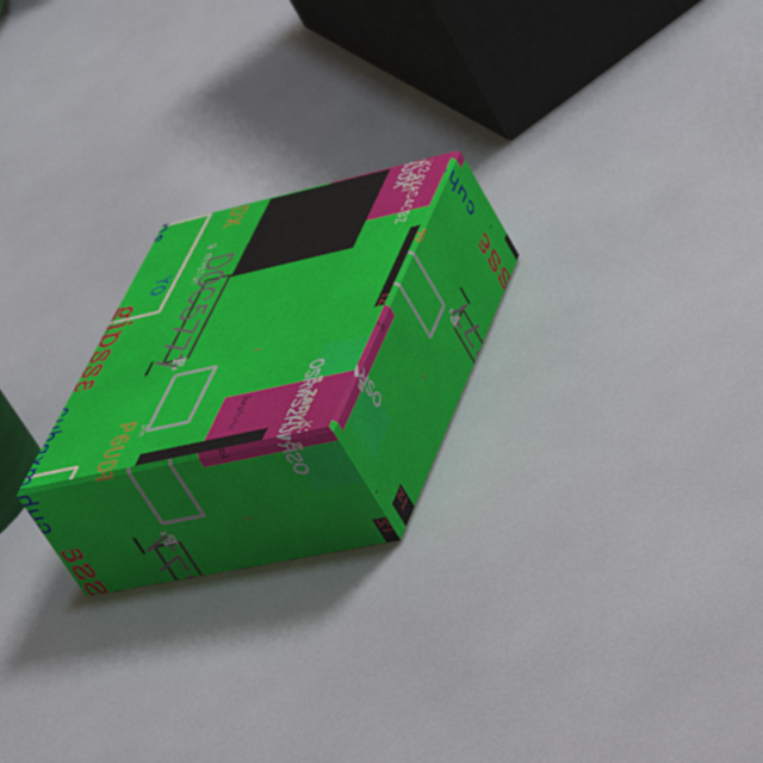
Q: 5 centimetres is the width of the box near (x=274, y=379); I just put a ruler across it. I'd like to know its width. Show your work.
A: True span: about 5.0 cm, as given
There's nothing to calculate: the width is 5.0 cm.
